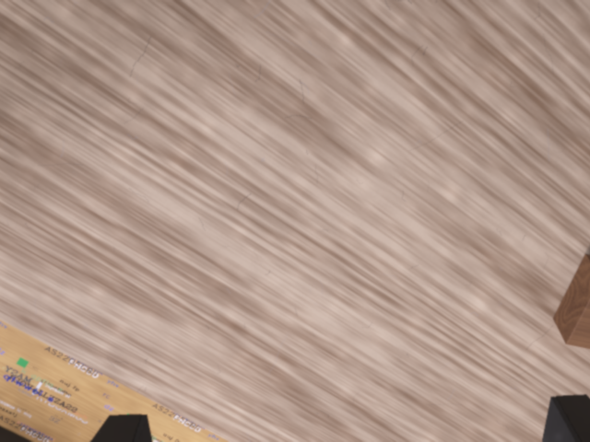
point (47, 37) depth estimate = 243mm
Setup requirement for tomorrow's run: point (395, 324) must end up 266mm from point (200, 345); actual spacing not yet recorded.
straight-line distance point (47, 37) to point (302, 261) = 148mm
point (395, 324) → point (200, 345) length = 105mm
